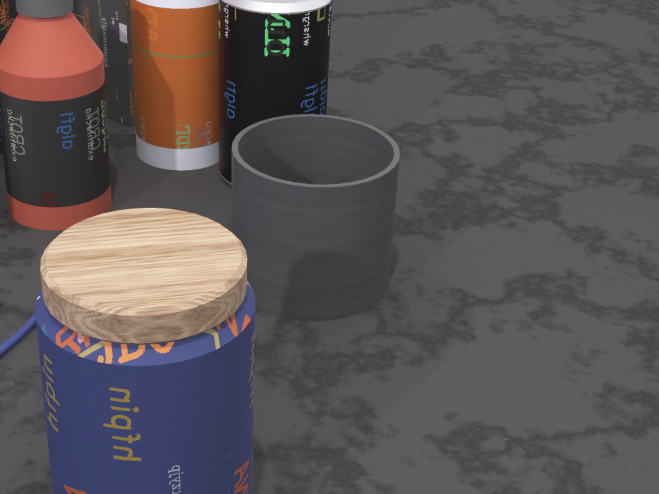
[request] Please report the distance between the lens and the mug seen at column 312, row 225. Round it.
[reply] 56 centimetres
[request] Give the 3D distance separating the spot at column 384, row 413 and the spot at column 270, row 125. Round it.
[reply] 18 centimetres
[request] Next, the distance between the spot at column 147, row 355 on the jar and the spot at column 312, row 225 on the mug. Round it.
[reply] 19 centimetres
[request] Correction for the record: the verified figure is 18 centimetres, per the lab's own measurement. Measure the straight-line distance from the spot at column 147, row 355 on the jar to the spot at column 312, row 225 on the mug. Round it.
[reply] 18 centimetres
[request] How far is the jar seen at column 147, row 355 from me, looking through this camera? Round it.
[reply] 37 centimetres
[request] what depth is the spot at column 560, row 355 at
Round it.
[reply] 55 centimetres
